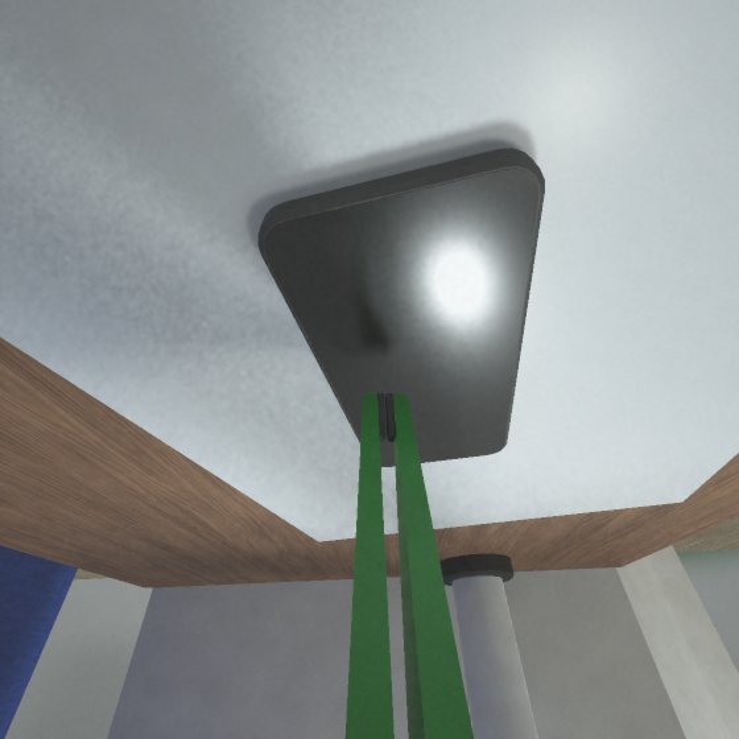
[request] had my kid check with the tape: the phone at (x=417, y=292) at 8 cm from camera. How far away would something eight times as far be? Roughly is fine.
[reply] 64 cm
